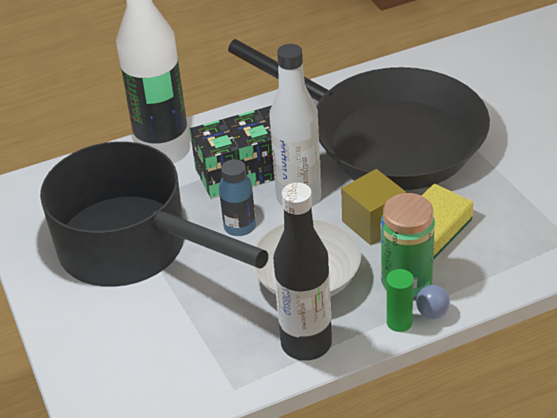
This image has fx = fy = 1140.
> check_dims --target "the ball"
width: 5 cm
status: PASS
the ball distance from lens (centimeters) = 173
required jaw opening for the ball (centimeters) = 5
